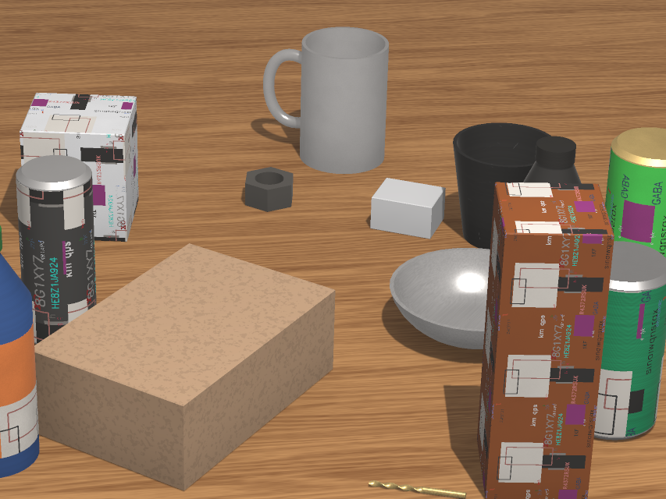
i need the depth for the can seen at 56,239 ~140 centimetres
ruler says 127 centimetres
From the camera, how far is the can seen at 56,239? 127 centimetres
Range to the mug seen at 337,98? ~153 centimetres
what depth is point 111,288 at ~139 centimetres
